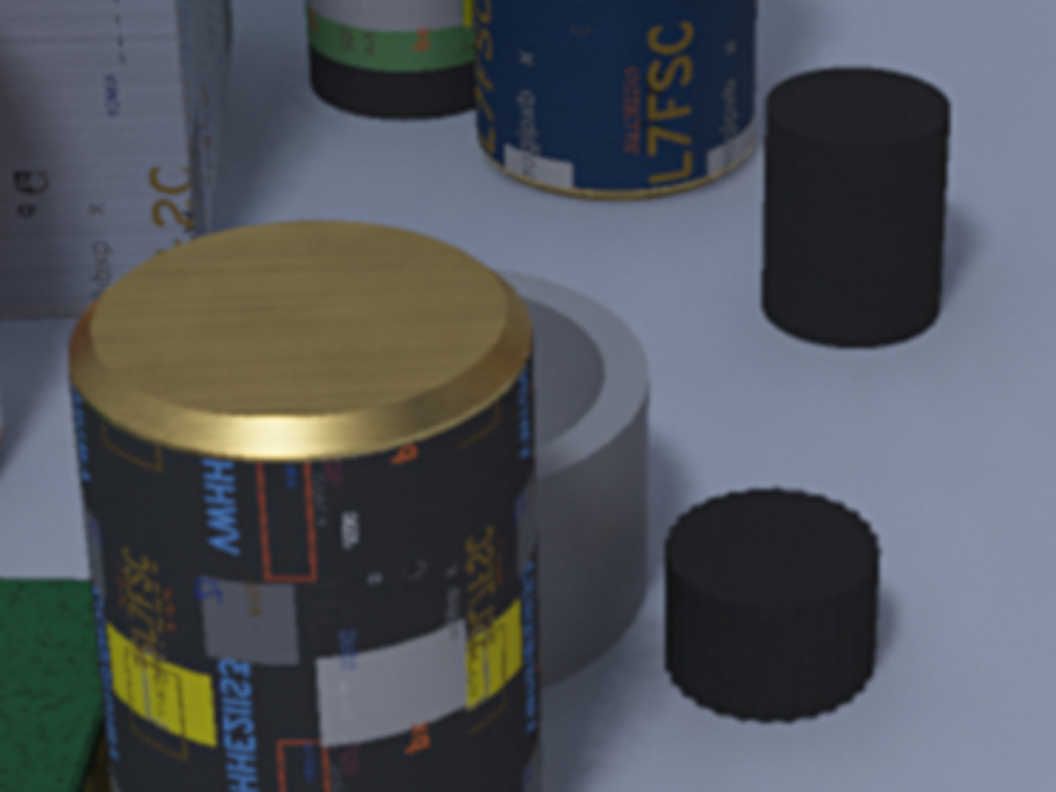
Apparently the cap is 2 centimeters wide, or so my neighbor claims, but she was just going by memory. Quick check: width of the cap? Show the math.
Distance: about 55.6 cm
Edges: (665, 606), (875, 606)
Span in the image = 875 - 665 = 210 px
Focal length: about 2910 px
True span = distance * span in the image / focal length = 55.6 * 210 / 2910 = 4.0 cm
